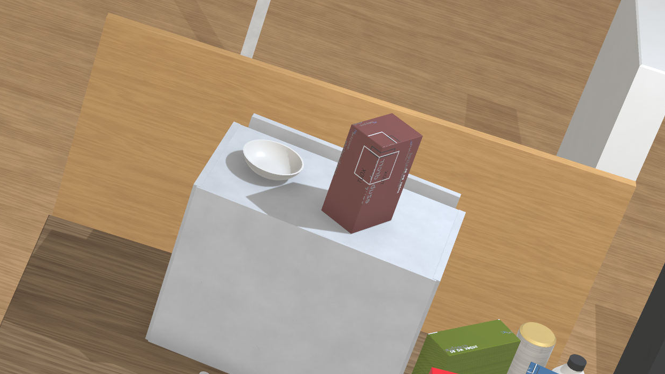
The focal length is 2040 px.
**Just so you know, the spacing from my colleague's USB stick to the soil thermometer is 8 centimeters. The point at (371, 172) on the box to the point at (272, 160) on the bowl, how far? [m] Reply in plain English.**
approx 0.23 metres

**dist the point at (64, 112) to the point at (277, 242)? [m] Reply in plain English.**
Looks like 2.1 metres.

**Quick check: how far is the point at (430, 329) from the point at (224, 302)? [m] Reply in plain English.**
My estimate is 0.68 metres.

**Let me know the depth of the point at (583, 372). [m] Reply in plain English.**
3.42 metres.

